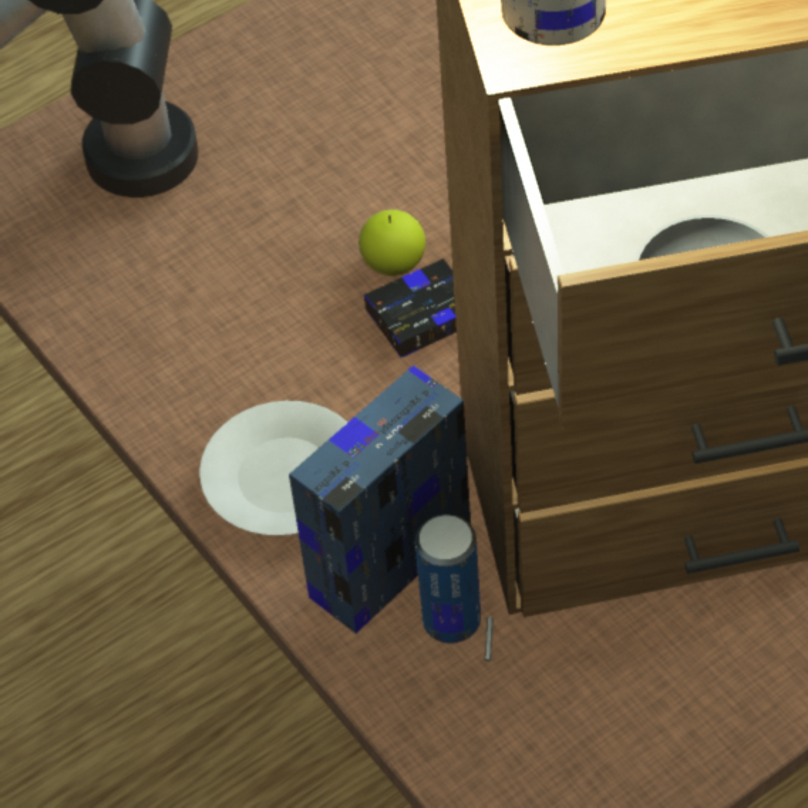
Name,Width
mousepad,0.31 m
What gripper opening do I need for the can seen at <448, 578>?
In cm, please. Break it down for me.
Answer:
Depth ≈ 203.9 cm
Edge pixels: (418, 580), (478, 577)
Span in the image = √((478 − 418)² + (580 − 577)²) = 60 px
Focal length ≈ 2360 px
Real span = depth × span in the image / focal length = 203.9 × 60 / 2360 = 5.2 cm
